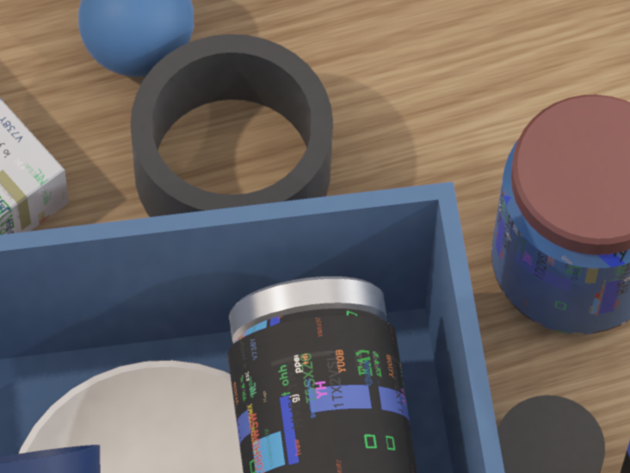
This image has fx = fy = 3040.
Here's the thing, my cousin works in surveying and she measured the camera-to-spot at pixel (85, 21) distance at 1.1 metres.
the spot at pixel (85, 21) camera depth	1.1 metres
